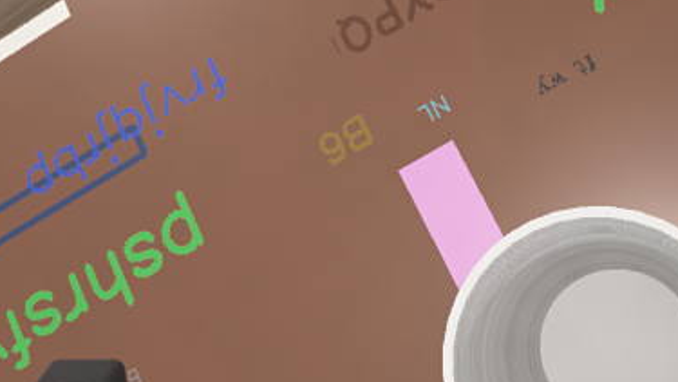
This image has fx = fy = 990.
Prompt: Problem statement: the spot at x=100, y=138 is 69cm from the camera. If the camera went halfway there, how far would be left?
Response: 34.5cm

